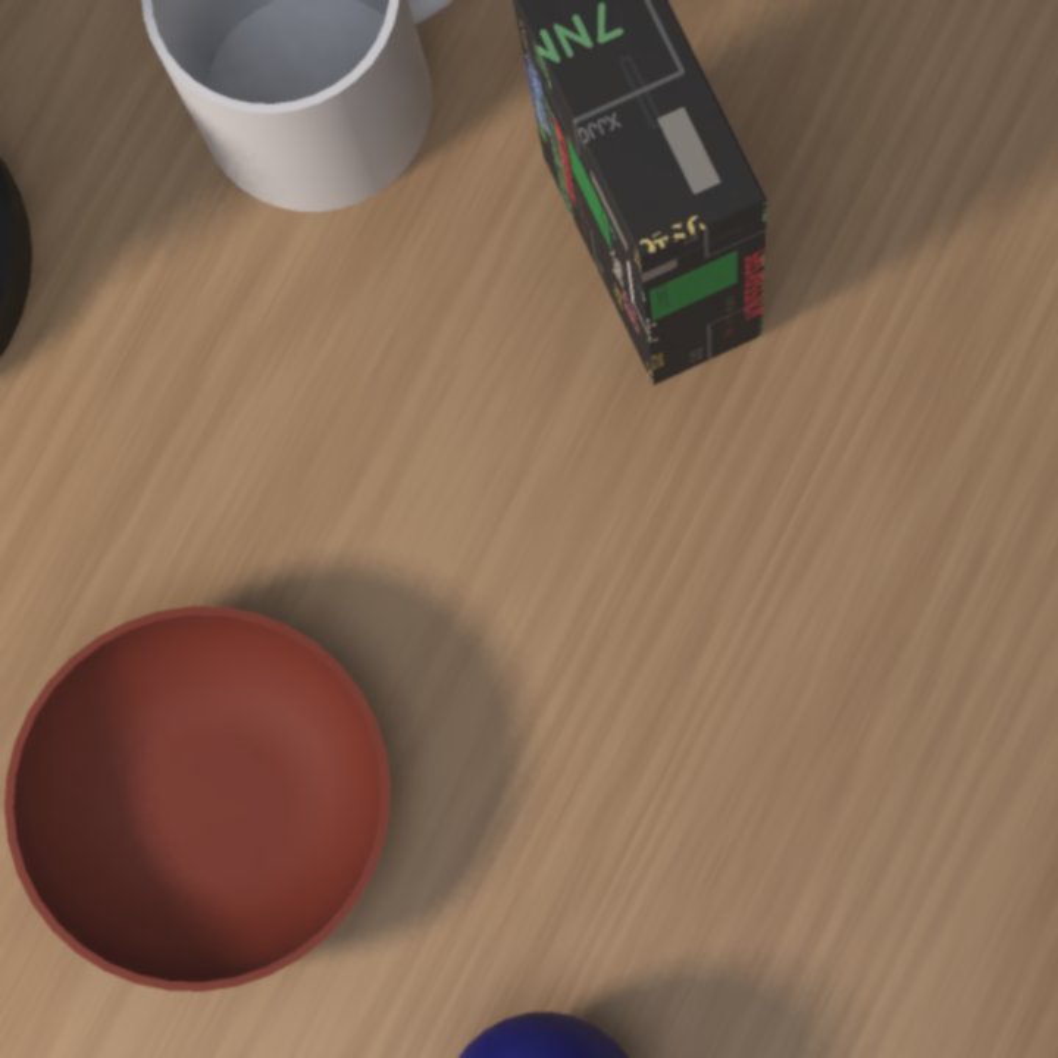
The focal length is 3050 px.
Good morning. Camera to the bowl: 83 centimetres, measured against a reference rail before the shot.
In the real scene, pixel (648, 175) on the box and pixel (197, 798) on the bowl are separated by 22.4 centimetres, point to point.
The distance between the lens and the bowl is 83 centimetres.
